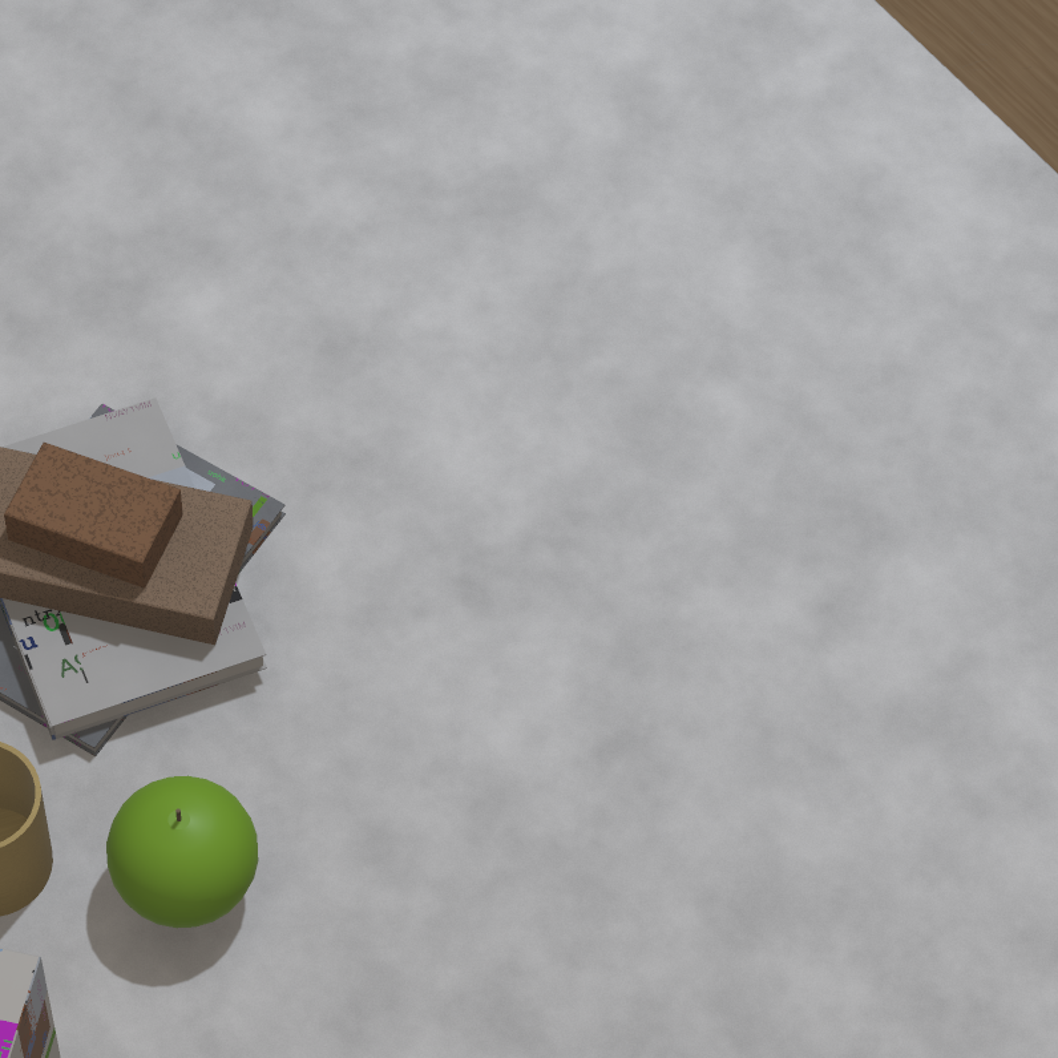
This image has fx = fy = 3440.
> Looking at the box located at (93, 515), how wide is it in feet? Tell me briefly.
Maybe 0.2 feet.
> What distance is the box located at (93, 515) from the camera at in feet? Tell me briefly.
Estimated at 6.2 feet.
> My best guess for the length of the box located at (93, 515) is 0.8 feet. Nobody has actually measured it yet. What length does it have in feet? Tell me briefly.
Around 0.3 feet, longest side.
